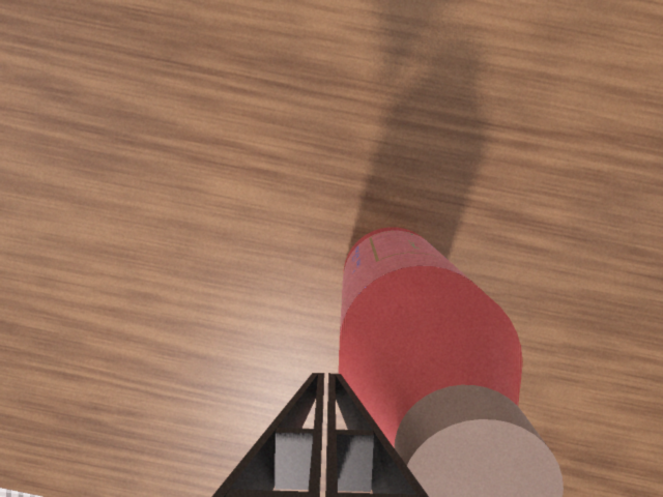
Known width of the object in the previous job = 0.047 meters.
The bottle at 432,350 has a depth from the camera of 0.106 meters.
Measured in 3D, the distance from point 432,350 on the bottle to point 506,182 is 0.166 meters.
